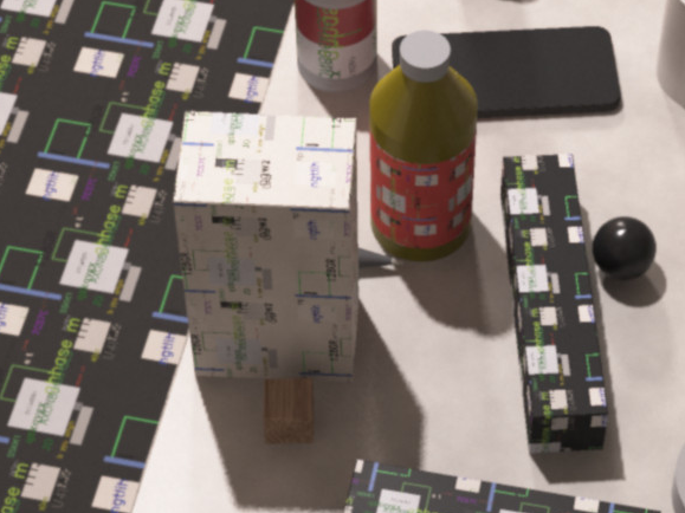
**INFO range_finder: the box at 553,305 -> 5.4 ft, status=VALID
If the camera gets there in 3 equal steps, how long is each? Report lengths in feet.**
1.8 ft

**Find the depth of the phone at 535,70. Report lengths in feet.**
About 6 ft

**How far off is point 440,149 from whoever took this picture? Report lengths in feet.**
About 5.3 ft

